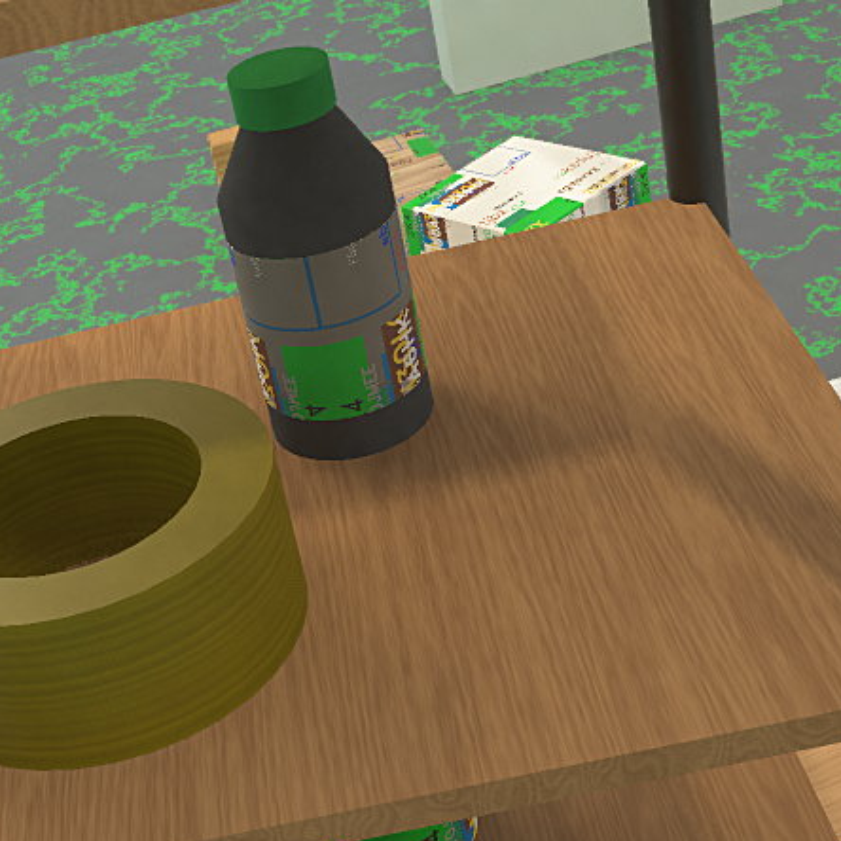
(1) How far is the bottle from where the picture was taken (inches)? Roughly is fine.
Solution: 21 inches
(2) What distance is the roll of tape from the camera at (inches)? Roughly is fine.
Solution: 18 inches
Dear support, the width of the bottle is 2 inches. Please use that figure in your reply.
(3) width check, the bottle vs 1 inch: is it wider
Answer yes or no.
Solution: yes
